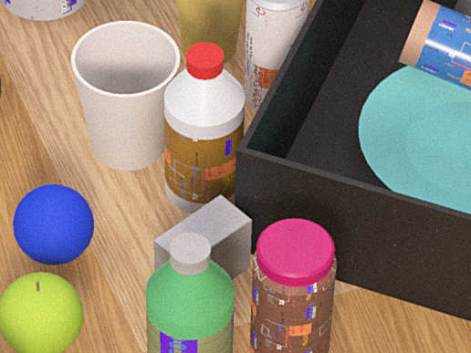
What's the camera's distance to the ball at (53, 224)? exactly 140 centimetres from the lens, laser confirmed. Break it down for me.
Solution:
Distance from the camera = 140.0 cm, as given
There's nothing to calculate: the depth is 140.0 cm.
